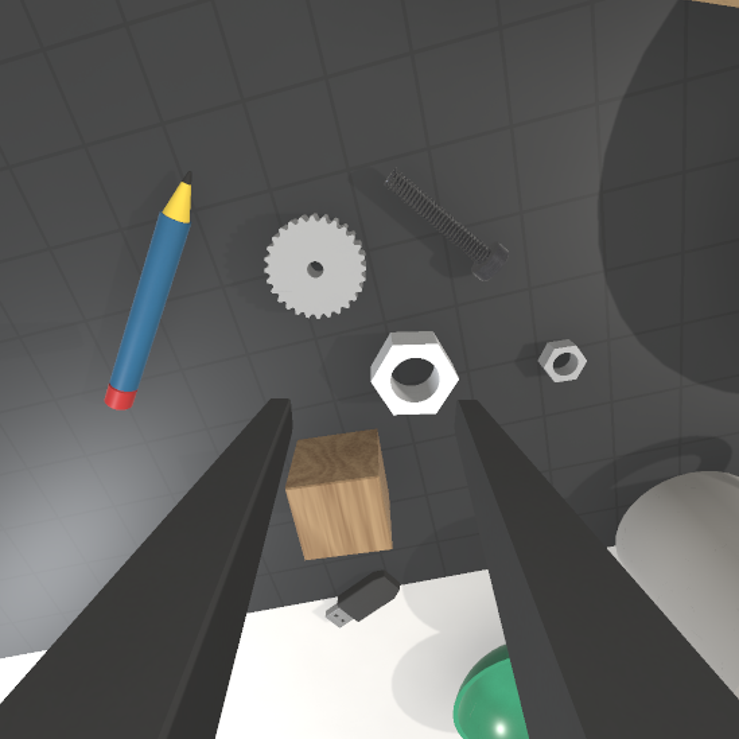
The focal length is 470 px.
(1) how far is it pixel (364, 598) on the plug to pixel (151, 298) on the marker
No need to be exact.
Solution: 19 cm.
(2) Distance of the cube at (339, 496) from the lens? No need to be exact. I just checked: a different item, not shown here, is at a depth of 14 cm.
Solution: 19 cm.
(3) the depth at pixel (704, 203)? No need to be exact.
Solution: 19 cm.
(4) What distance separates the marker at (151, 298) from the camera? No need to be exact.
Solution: 19 cm.
